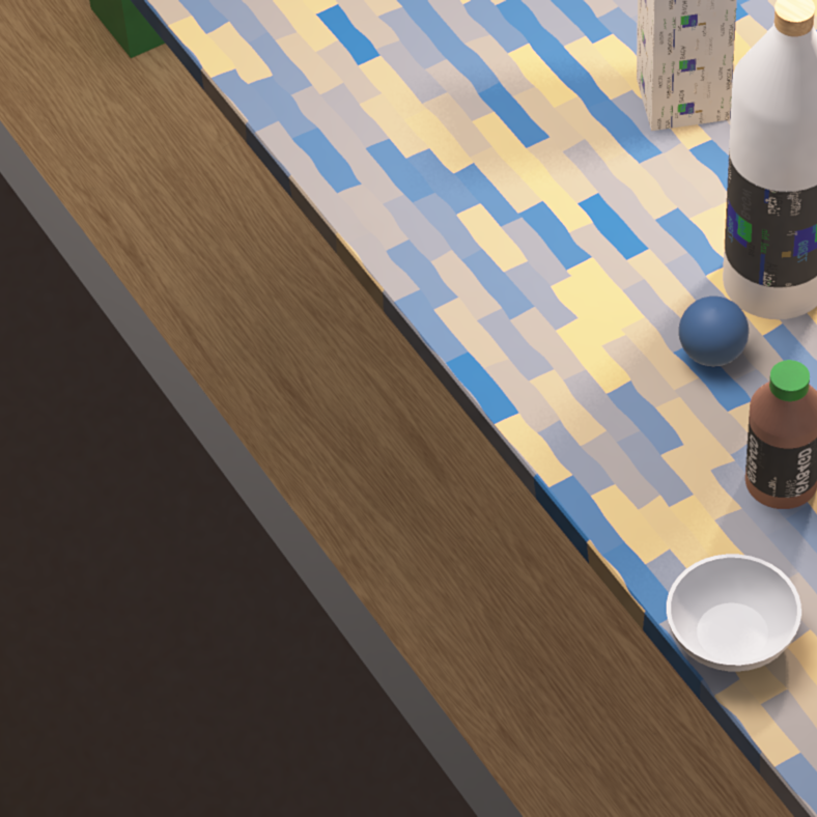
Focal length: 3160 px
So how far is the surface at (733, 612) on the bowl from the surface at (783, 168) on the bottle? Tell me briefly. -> They're about 1.1 feet apart.
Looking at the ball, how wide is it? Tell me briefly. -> 0.2 feet wide.
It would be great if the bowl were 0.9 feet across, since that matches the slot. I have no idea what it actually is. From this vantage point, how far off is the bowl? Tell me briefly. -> The depth is 7.9 feet.
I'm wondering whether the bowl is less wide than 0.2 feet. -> no
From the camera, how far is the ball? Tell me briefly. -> It's roughly 8.3 feet from the lens.
